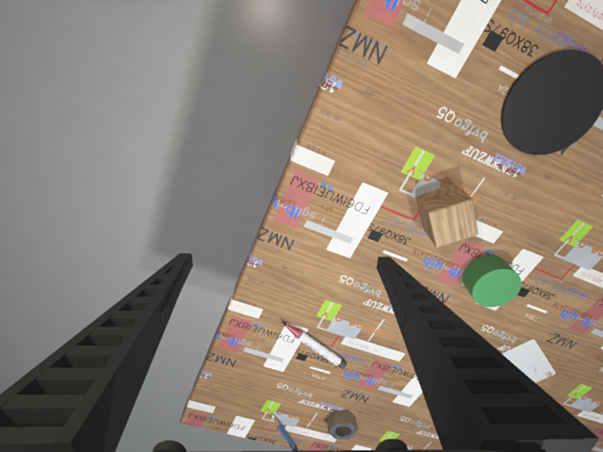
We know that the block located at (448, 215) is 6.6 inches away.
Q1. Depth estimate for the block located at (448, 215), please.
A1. It's 6.6 inches.

